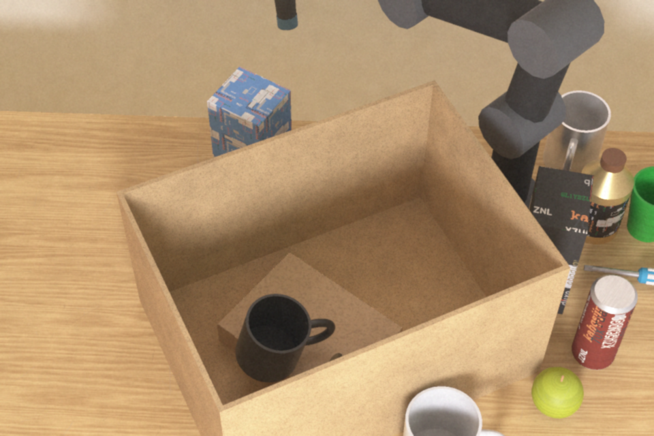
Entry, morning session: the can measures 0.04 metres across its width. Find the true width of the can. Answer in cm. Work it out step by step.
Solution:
True span = 4.0 cm (your figure)
Answer: 4.0 cm
